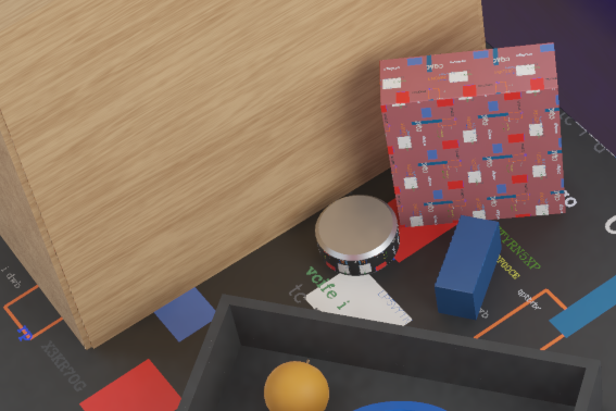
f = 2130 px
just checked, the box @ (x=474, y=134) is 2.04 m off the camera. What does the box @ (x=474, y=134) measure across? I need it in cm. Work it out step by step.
Depth ≈ 204.0 cm (as stated)
Edges: (387, 143), (559, 127)
Size in pixels = √((559 - 387)² + (143 - 127)²) = 173 px
True size = depth × size in pixels / focal length = 204.0 × 173 / 2130 = 16.6 cm
